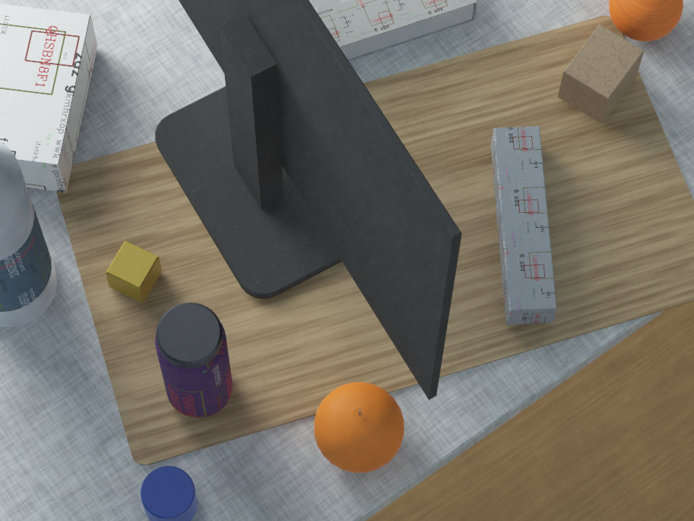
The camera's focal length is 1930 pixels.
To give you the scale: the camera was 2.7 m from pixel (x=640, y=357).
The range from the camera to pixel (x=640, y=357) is 2.7 m.
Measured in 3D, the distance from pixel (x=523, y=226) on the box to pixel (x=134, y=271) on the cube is 0.4 m.
